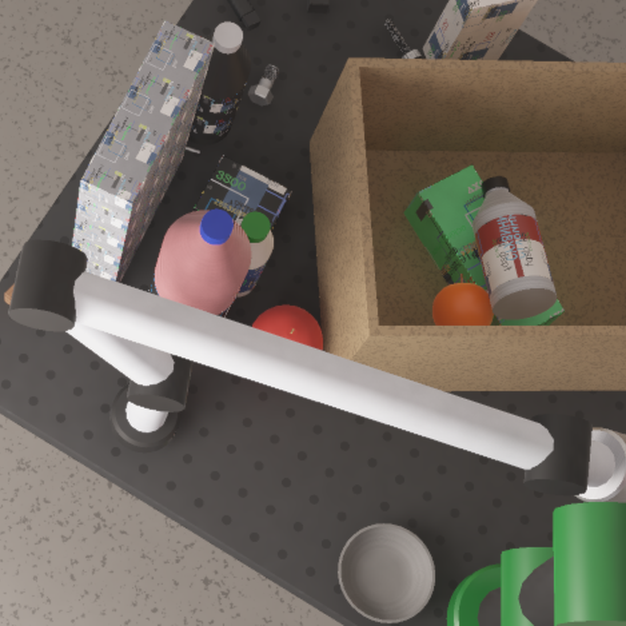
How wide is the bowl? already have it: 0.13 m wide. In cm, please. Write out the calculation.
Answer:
Physical size ≈ 13.0 cm (as stated)
So the width is 13.0 cm.
